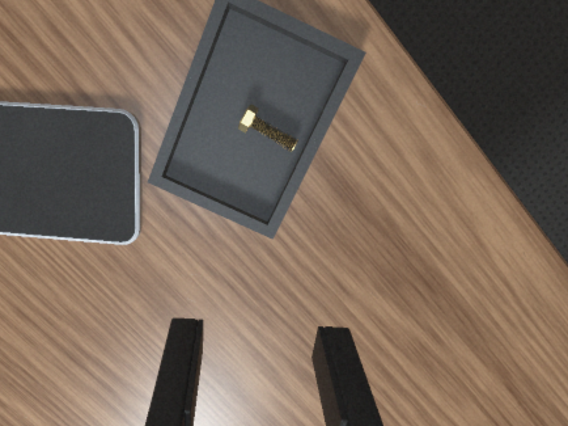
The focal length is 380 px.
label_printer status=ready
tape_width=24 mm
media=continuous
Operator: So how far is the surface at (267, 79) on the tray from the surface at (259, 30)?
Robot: 24 mm
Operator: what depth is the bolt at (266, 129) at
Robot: 210 mm
